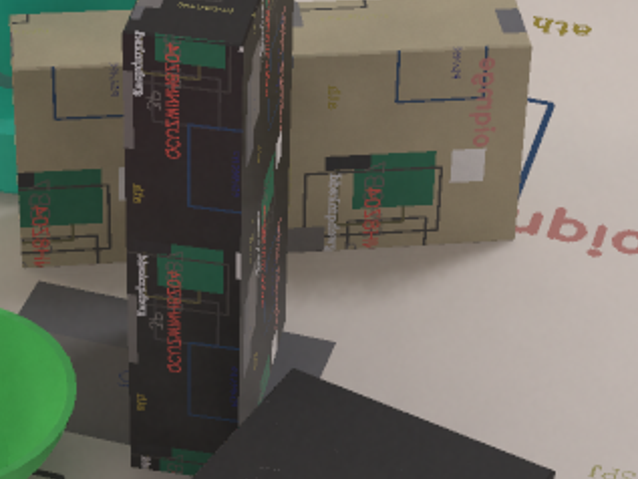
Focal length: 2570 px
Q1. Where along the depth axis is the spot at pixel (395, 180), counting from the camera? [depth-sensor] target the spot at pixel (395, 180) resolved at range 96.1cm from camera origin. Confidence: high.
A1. 96.1cm

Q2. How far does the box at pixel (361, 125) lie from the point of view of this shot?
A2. 94.4cm

